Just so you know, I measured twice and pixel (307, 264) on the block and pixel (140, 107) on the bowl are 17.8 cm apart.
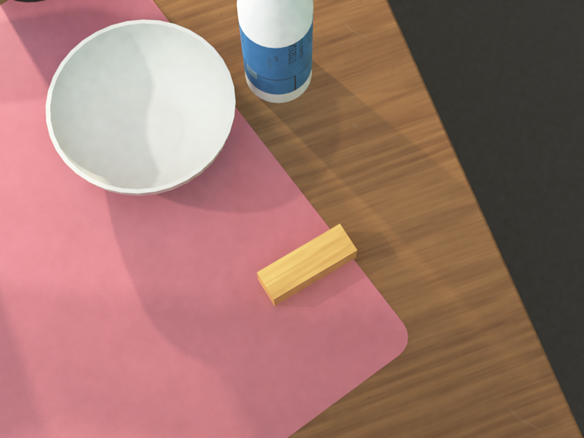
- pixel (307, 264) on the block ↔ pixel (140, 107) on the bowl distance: 17.8 cm
